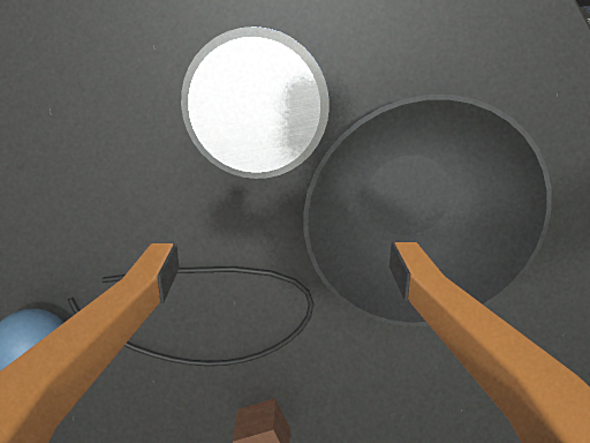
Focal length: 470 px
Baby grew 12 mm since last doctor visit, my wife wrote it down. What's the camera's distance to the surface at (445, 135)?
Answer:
319 mm.
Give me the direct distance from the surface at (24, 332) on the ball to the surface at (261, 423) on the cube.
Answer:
197 mm.
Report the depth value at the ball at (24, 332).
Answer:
339 mm.
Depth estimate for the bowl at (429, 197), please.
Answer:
342 mm.
